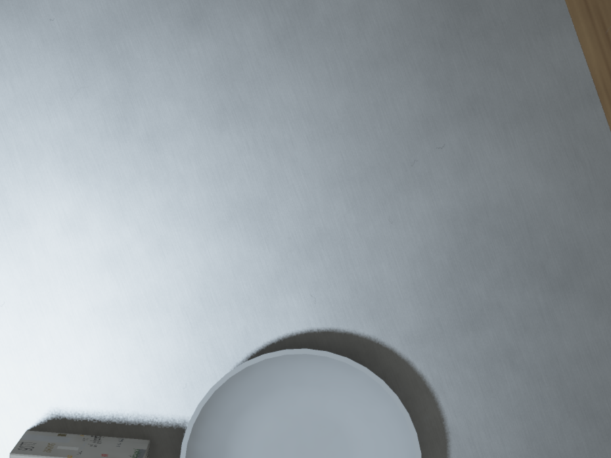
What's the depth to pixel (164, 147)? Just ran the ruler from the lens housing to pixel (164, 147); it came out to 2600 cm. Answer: Roughly 145 cm. The 2600 cm figure must have the wrong number or unit.
